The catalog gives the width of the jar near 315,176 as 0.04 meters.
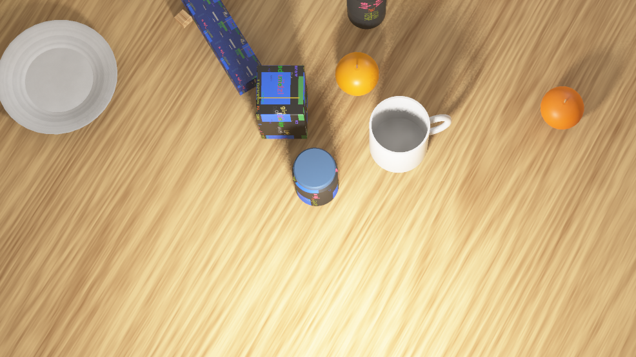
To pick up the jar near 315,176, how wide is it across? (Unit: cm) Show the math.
Real size ≈ 4.0 cm, as given
Answer: 4.0 cm
